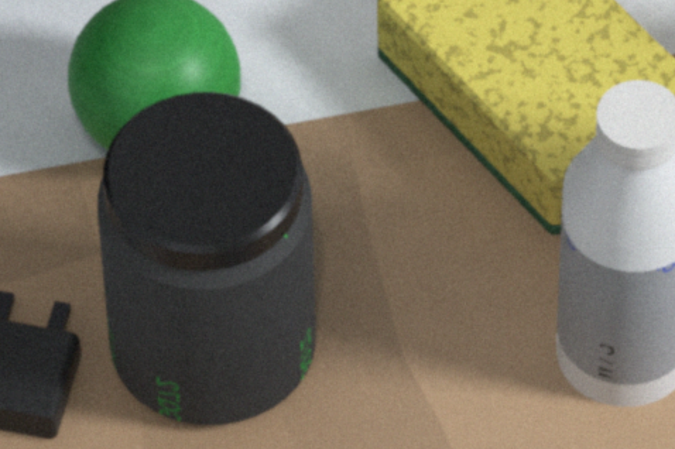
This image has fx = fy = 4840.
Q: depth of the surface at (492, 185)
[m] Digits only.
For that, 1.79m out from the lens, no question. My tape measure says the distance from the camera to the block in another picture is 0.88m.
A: 1.79
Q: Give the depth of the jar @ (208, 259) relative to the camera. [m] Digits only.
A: 1.64
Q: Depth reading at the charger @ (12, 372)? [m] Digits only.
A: 1.72
